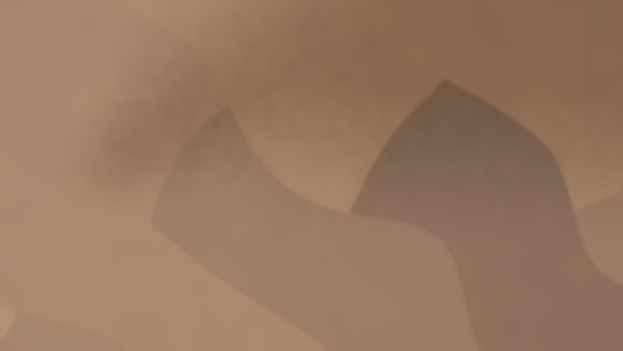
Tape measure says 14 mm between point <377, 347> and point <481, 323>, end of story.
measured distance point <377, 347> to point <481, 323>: 14 mm.
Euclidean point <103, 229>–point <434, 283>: 44 mm.
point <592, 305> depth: 139 mm.
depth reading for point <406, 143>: 127 mm.
